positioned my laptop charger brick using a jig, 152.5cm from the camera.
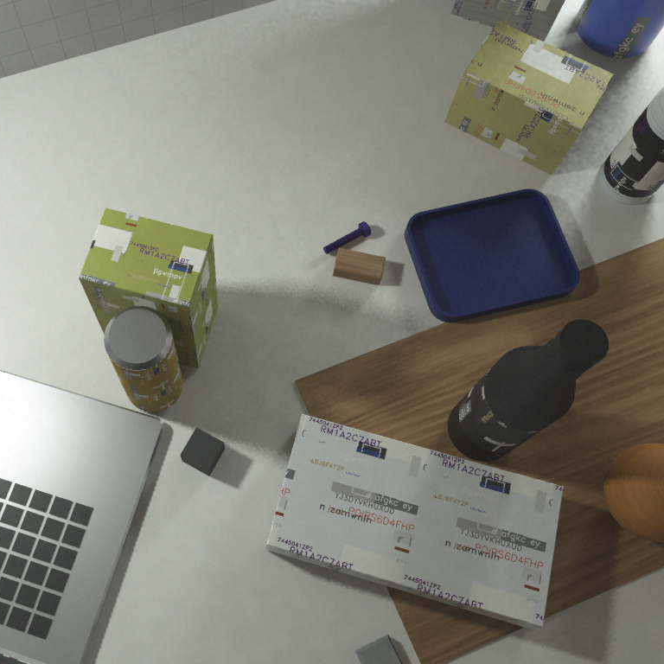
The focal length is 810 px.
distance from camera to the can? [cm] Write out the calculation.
Real span ~ 4.8 cm
Endpoints: (115, 369), (175, 349)
Span in the image = sqrt((175 - 115)**2 + (369 - 349)**2) = 63 px
Depth = focal length * real span / span in the image = 810 * 4.8 / 63 = 61.7 cm
